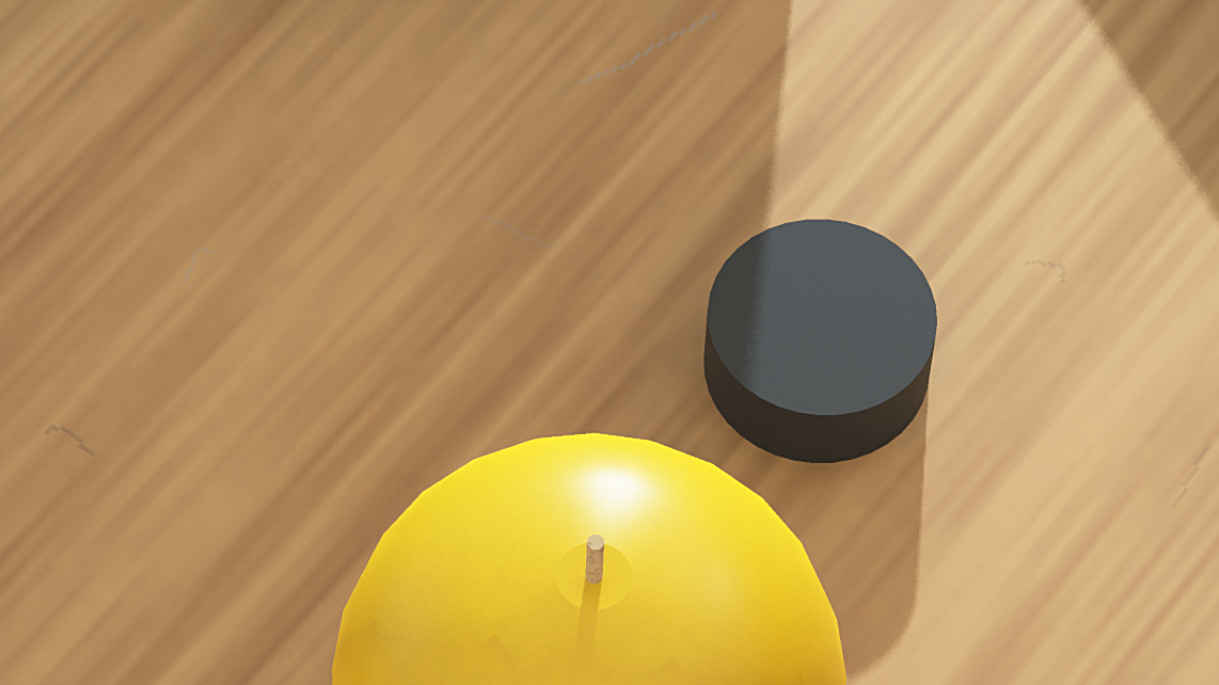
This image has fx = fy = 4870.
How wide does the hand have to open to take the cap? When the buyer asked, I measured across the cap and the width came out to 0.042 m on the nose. 0.042 m wide.
